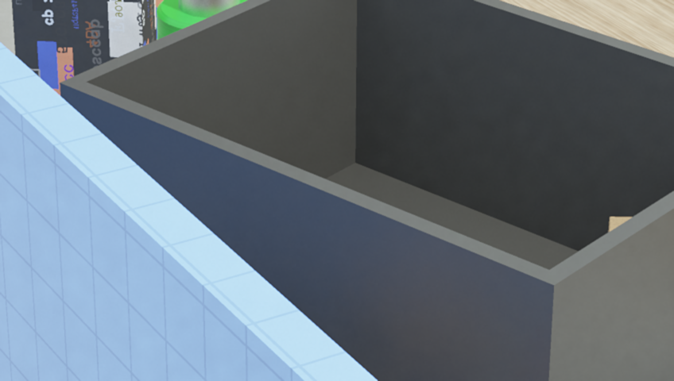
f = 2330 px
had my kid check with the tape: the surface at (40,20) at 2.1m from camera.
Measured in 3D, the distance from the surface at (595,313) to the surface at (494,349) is 0.07m.
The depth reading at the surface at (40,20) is 2.1m.
